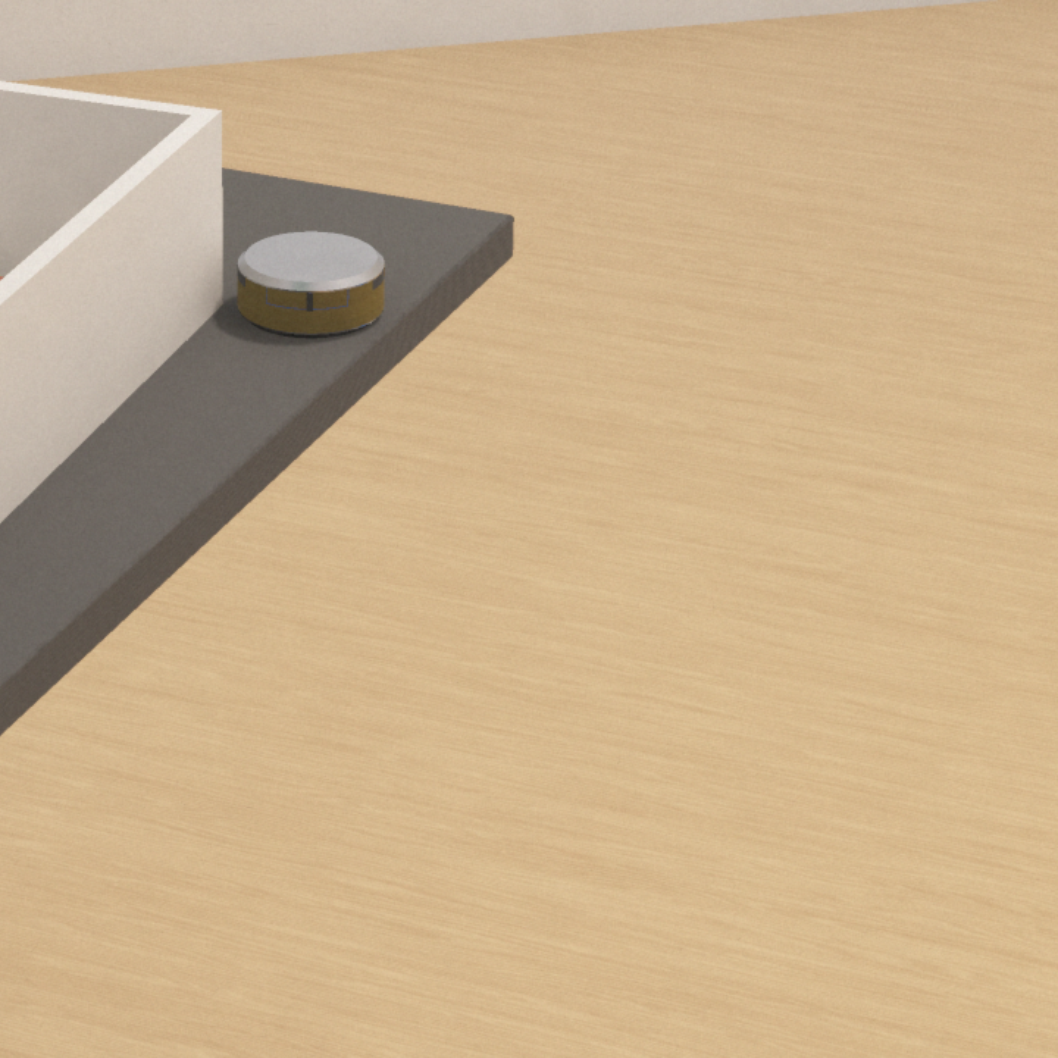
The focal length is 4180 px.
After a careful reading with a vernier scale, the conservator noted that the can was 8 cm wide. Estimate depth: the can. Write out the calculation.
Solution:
Physical size = 8.0 cm (as stated)
Opposite edges: (238, 285), (384, 285)
Size in the image = 384 - 238 = 146 px
Depth = focal length × physical size / size in the image = 4180 × 8.0 / 146 = 229.0 cm
